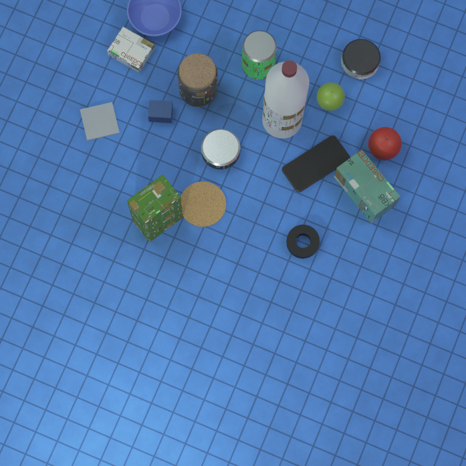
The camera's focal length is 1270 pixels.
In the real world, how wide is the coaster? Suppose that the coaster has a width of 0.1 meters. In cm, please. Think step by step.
True size = 10.0 cm, as given
There's nothing to calculate: the width is 10.0 cm.
